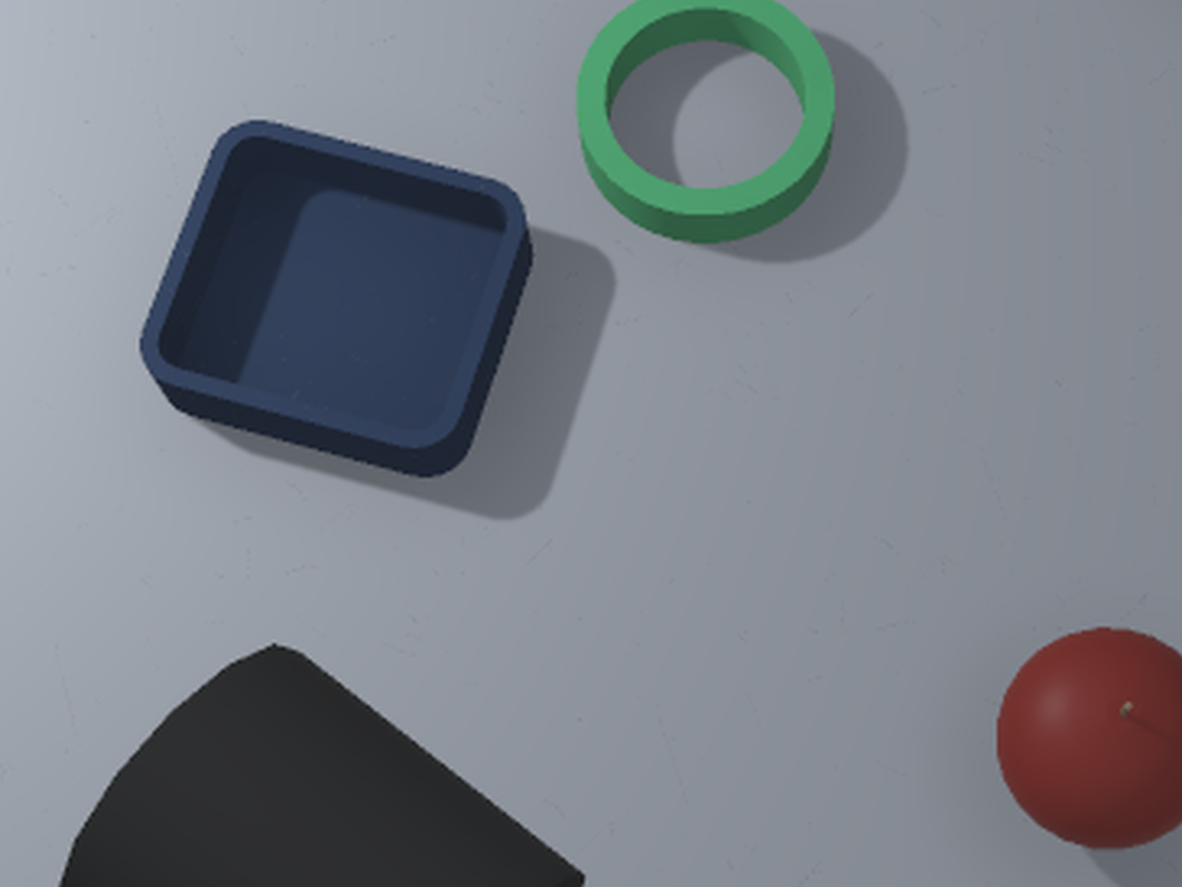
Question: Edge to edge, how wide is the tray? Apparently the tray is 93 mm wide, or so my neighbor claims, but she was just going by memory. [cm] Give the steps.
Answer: Depth ≈ 84.4 cm
Edge pixels: (174, 251), (506, 342)
Size in pixels = √((506 − 174)² + (342 − 251)²) = 344 px
Focal length ≈ 2300 px
Real size = depth × size in pixels ÷ focal length = 84.4 × 344 ÷ 2300 = 12.6 cm
